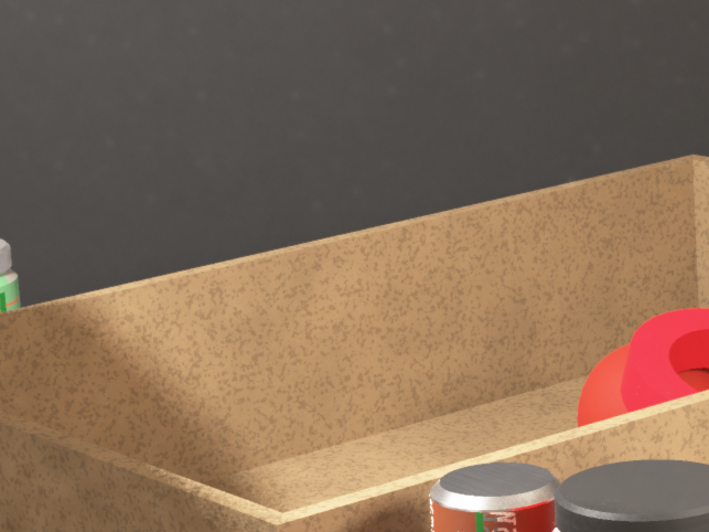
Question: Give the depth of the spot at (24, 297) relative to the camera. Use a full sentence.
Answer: The camera sees the spot at (24, 297) at a depth of 205.7 cm.

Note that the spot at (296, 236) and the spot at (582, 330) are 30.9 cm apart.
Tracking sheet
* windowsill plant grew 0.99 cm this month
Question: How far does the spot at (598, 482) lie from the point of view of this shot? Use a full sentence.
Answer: Measured from the camera, the spot at (598, 482) is 115.1 cm away.

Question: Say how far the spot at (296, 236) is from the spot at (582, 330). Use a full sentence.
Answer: From the spot at (296, 236) to the spot at (582, 330) it is 30.9 cm.

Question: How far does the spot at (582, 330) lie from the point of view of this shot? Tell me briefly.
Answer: The depth at the spot at (582, 330) is 181 cm.

